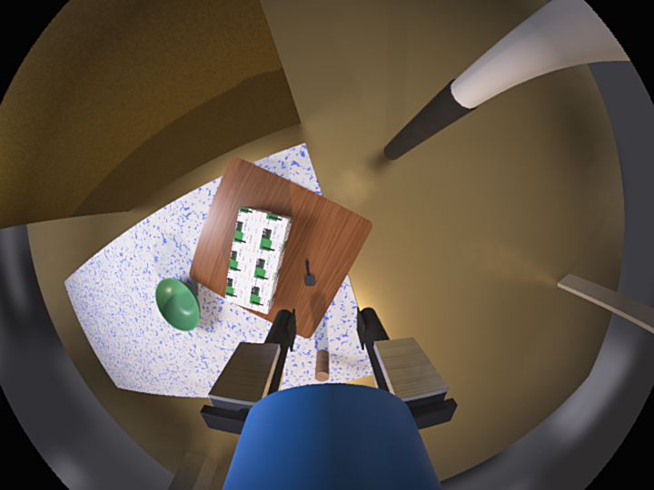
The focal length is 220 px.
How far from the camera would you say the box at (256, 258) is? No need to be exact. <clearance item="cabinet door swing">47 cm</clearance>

roughly 40 cm

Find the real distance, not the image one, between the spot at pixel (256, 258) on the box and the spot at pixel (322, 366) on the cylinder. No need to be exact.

roughly 27 cm

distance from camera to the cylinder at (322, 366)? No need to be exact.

roughly 43 cm

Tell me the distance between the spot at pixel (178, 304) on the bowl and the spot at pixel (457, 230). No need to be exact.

roughly 129 cm

